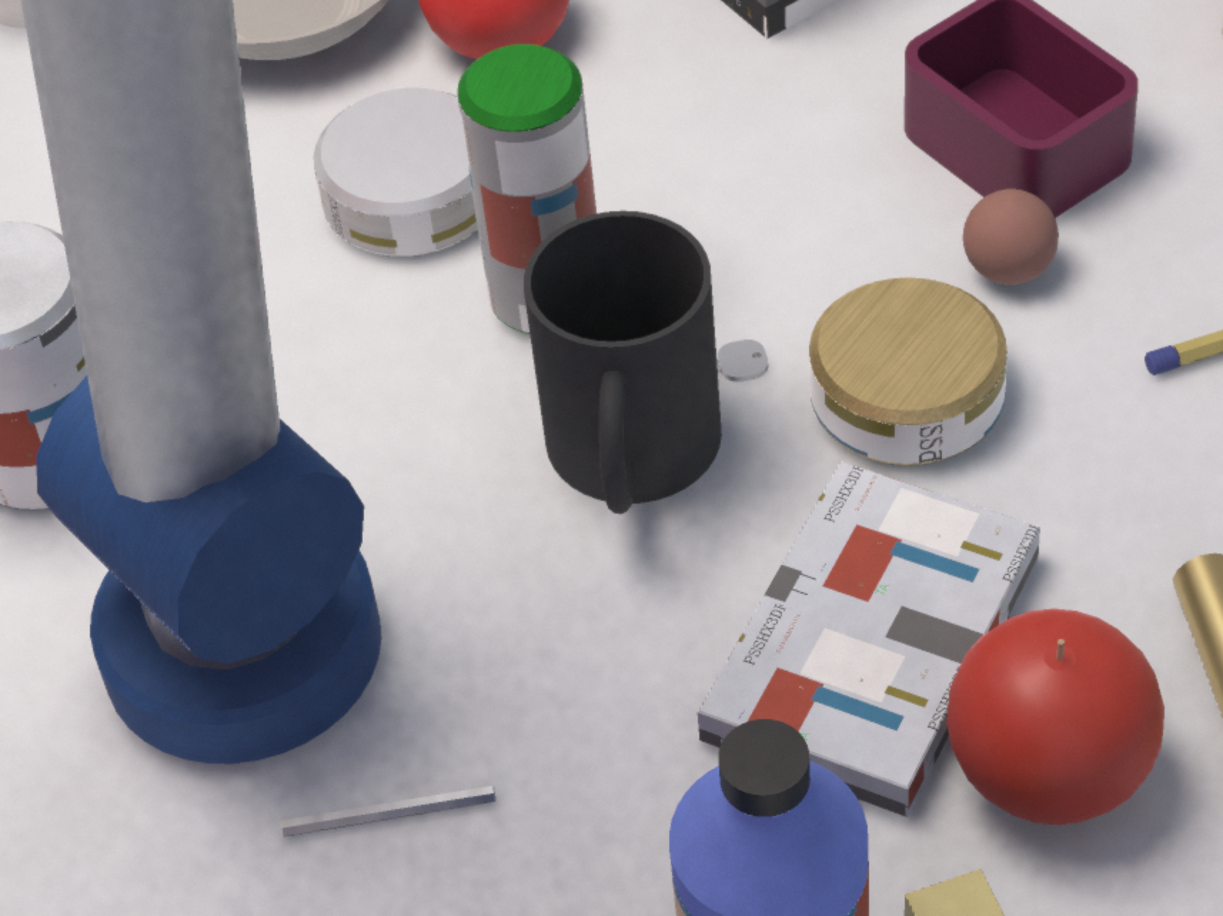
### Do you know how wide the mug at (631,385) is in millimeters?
75

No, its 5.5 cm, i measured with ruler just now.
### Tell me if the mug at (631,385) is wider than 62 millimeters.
No

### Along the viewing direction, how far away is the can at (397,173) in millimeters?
950

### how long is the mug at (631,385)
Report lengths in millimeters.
91

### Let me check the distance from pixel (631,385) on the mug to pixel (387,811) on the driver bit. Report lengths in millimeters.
144

